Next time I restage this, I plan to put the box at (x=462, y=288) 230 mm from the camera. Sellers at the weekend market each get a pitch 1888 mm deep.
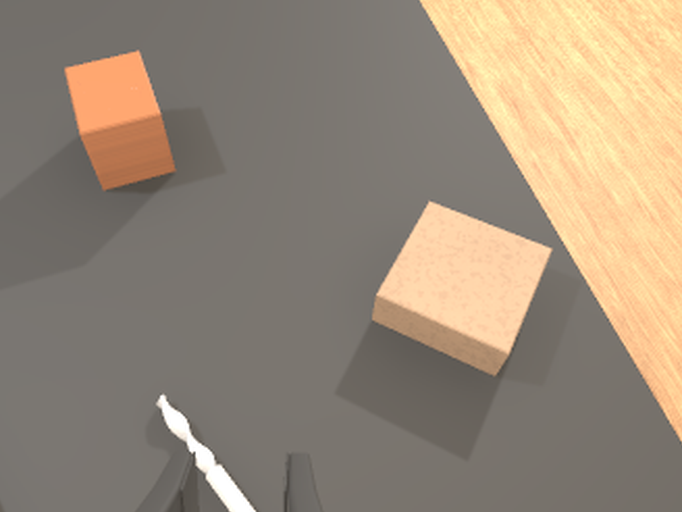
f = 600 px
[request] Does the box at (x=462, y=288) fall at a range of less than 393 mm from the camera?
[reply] yes
